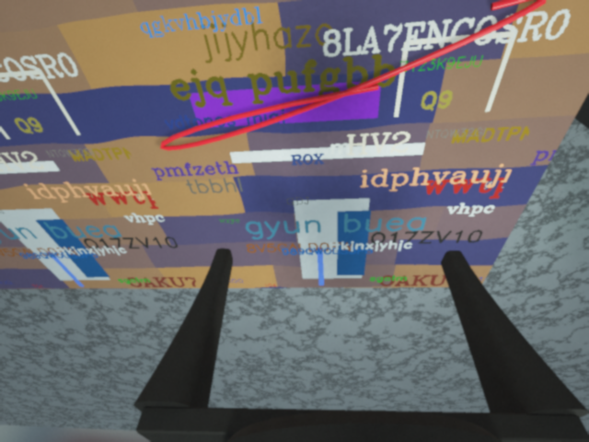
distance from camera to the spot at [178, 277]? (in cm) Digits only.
38.4
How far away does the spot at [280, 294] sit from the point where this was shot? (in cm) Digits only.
168.1
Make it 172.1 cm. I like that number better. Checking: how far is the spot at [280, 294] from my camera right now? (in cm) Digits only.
168.1
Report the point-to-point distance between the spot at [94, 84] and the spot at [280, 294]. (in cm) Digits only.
153.9
